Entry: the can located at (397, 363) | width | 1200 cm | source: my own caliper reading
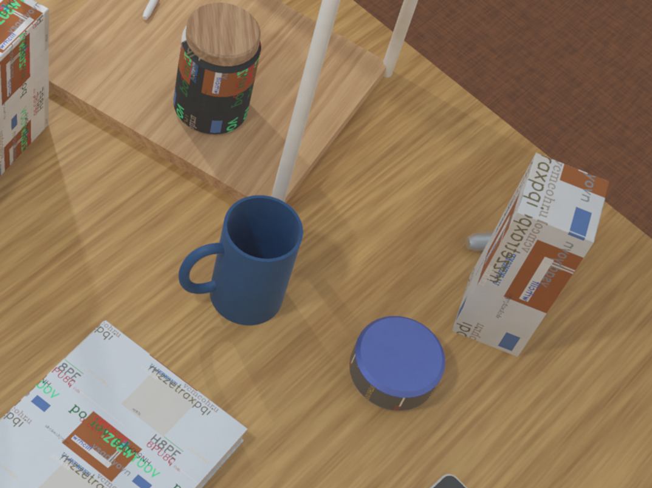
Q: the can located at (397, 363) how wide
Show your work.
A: 1200 cm can't be right, so I'll go by the picture.
Distance from the camera ≈ 113.9 cm
Opposite edges: (356, 343), (437, 383)
Apparent size = √((437 - 356)² + (383 - 343)²) = 90 px
Focal length ≈ 1250 px
Actual size = distance from the camera · apparent size / focal length = 113.9 · 90 / 1250 = 8.2 cm
